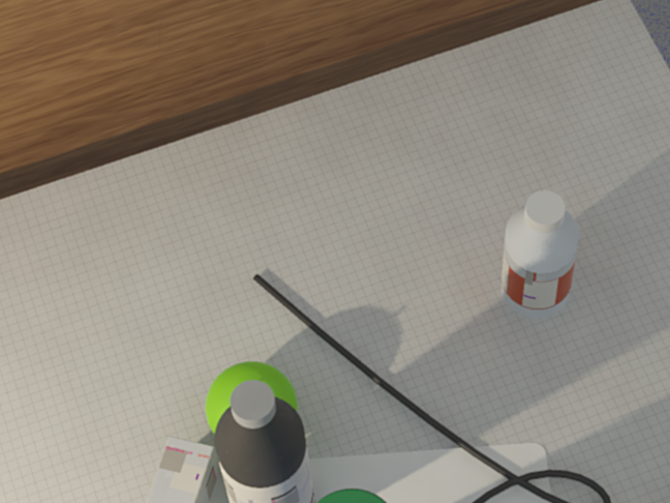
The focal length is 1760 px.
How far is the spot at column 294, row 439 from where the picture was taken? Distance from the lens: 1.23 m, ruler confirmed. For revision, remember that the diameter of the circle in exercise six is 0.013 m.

1.23 m.

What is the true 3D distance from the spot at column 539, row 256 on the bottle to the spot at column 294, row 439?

Approximately 0.26 m.

